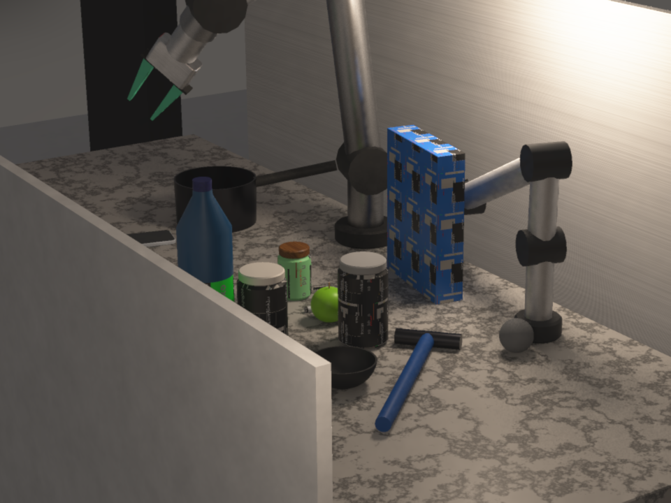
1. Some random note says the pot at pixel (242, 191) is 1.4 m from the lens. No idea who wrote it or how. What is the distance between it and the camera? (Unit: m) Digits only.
3.06
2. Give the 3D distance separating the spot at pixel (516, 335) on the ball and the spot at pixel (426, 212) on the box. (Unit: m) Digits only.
0.33
